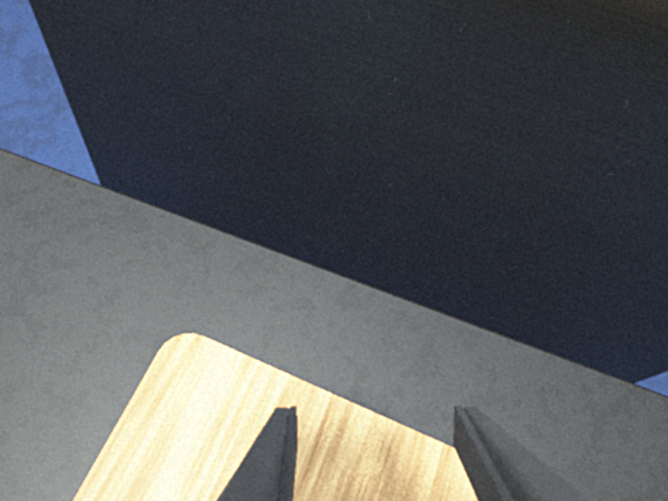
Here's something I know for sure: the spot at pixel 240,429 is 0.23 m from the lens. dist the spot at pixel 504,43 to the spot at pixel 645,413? 0.201 m
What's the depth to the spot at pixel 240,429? 0.23 m
